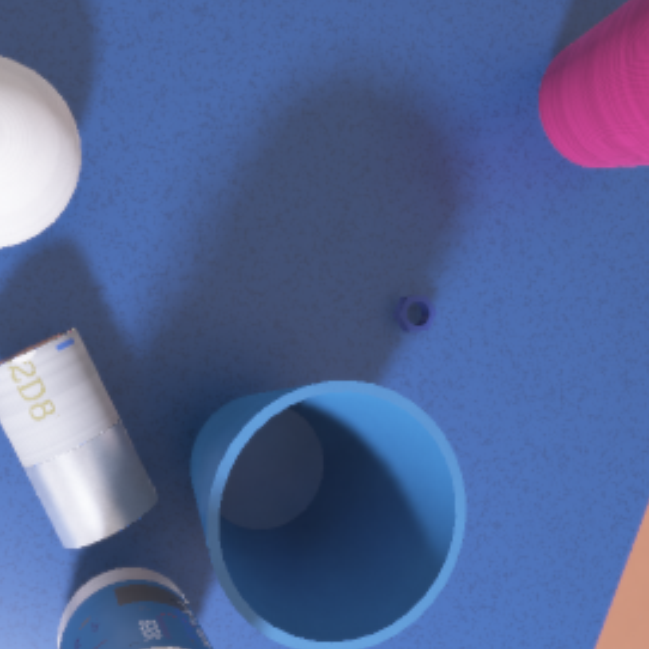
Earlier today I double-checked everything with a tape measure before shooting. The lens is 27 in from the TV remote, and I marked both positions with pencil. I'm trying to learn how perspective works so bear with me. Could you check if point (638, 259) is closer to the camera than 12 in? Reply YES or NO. NO
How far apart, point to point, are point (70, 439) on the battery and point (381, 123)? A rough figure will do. 6 in
